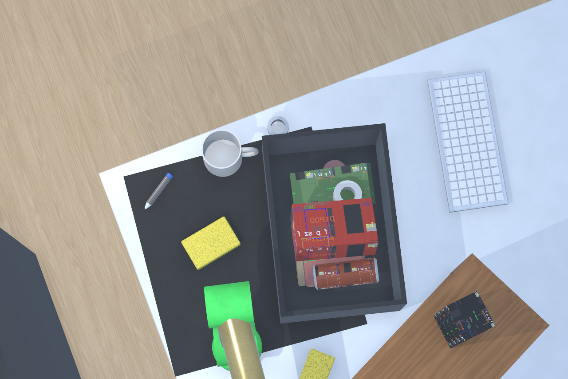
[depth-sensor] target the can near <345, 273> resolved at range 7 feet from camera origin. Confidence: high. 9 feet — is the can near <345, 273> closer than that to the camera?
Yep
